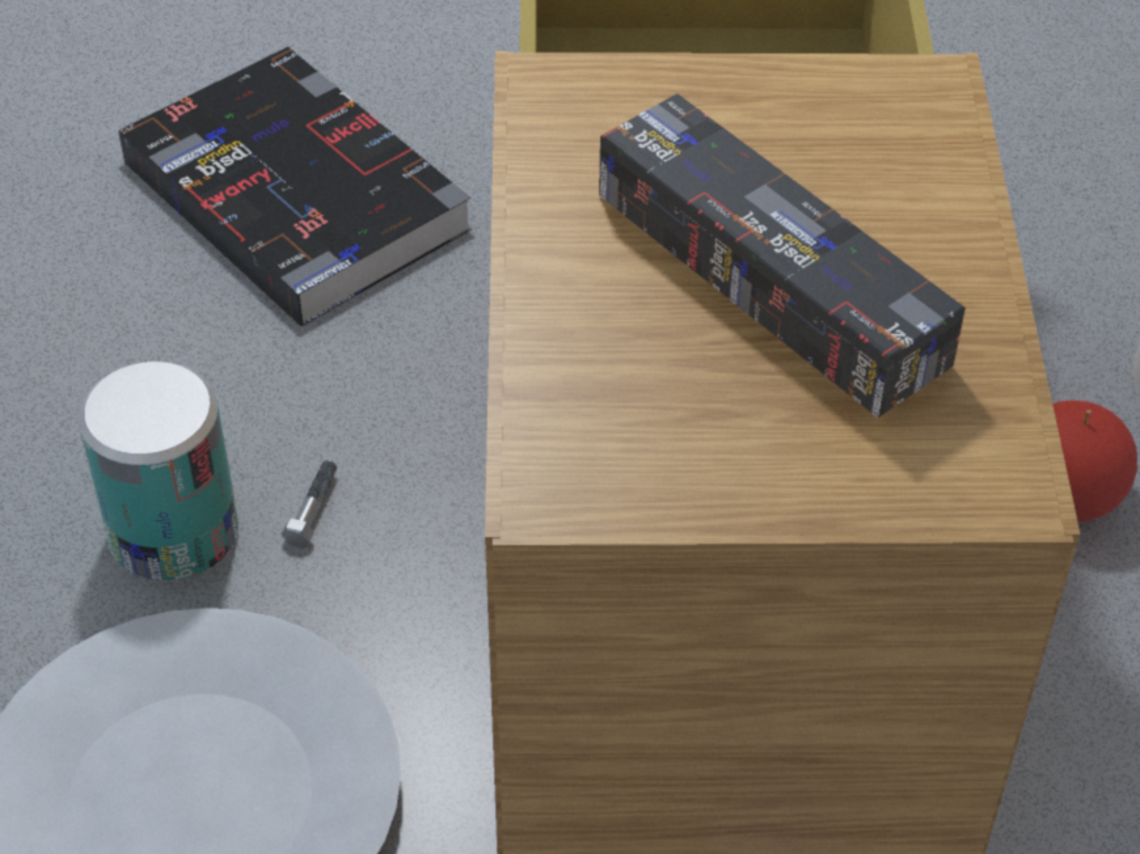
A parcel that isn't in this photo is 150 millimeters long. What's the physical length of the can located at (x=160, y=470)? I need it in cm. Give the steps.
Depth ≈ 118.3 cm
Edge pixels: (136, 365), (189, 577)
Size in the image = √((189 - 136)² + (577 - 365)²) = 219 px
Focal length ≈ 2140 px
Physical size = depth · size in the image / focal length = 118.3 · 219 / 2140 = 12.1 cm
